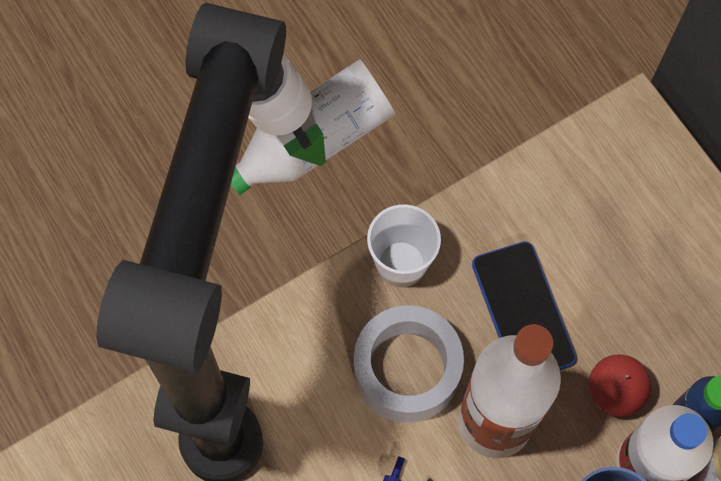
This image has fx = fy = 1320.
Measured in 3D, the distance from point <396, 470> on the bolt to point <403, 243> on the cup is 24.1 cm.
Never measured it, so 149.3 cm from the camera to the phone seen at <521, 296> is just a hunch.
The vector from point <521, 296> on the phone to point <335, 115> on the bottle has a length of 27.1 cm.
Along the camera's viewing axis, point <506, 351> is 112.1 cm out.
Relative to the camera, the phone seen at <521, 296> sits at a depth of 137.2 cm.
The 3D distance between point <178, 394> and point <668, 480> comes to 48.2 cm.
